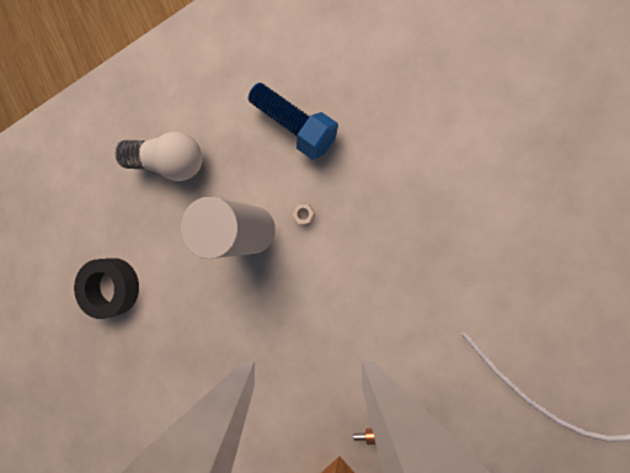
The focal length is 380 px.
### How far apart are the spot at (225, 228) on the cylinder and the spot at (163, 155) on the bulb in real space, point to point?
10.3 centimetres

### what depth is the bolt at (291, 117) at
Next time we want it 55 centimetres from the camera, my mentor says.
30.6 centimetres

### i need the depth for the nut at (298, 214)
32.5 centimetres

